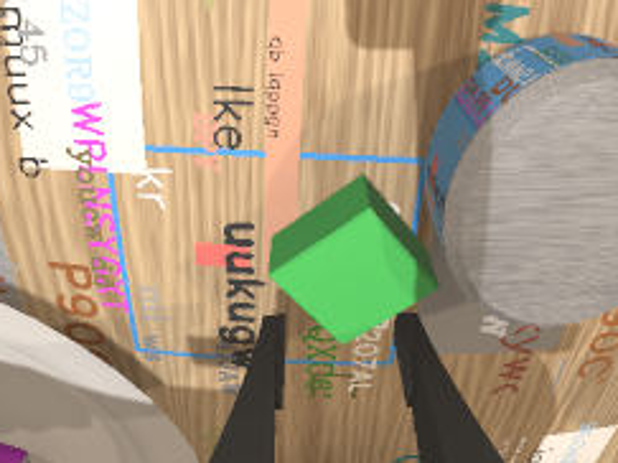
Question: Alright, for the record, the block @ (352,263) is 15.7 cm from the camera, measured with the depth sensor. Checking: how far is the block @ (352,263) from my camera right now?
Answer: 15.7 cm

